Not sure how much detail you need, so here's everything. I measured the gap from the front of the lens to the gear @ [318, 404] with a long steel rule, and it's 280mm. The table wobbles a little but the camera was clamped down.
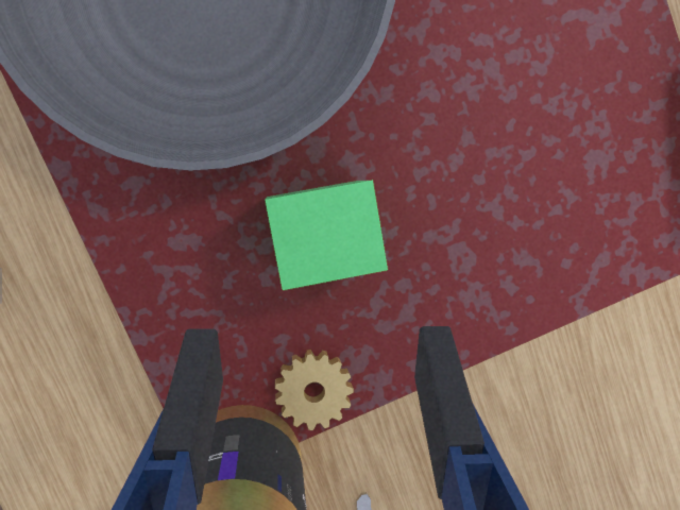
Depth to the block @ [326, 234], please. 232mm
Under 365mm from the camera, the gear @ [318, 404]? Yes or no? yes
